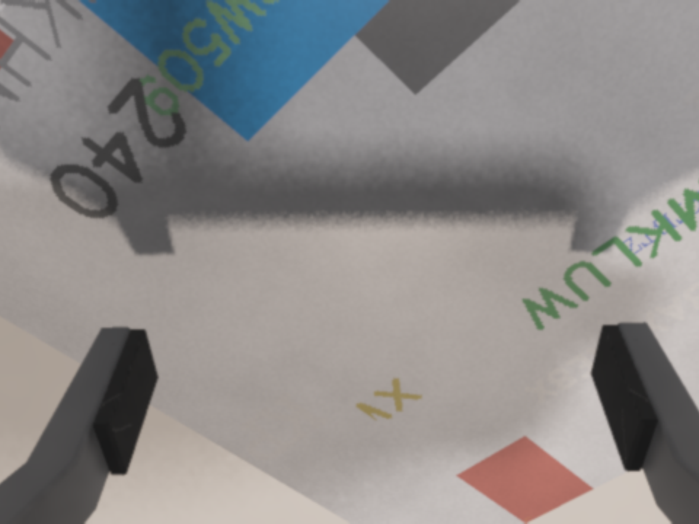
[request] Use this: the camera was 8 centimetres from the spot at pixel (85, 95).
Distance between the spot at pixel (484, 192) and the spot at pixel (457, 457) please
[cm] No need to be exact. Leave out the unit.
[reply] 5
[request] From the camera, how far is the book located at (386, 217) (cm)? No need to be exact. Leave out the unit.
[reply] 9
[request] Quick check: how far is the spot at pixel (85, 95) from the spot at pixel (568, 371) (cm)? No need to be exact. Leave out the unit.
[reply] 7
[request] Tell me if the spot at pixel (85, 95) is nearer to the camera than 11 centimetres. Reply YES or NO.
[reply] YES
